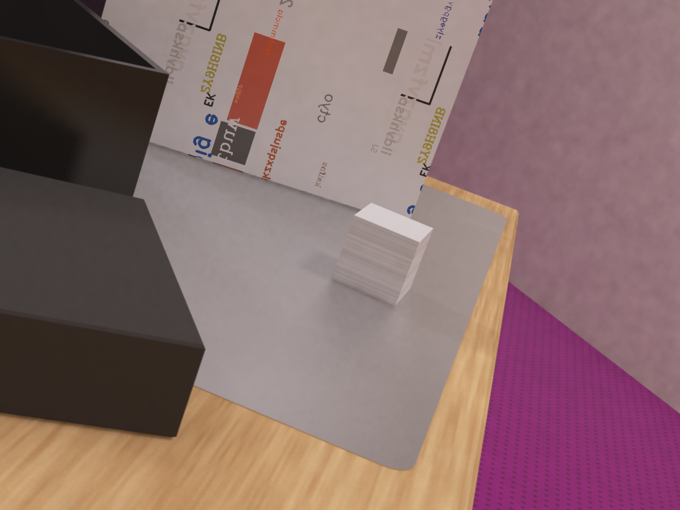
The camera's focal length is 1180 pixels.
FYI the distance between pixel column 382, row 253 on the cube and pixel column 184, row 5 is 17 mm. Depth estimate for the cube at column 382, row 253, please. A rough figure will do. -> It's 48 cm away.
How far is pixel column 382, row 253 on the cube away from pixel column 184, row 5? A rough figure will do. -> That 17 mm doesn't fit this picture. I'd estimate 17 cm.
